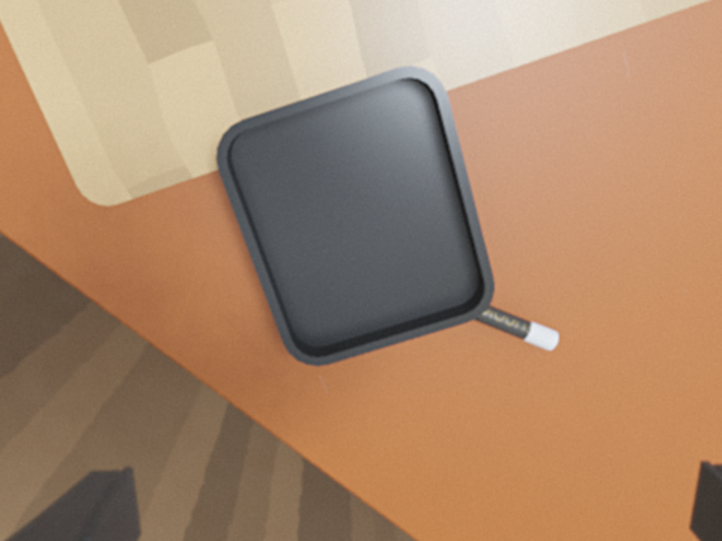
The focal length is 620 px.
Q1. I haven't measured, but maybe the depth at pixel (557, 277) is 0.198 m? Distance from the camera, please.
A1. Roughly 0.325 m.

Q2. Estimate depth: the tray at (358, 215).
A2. Roughly 0.307 m.

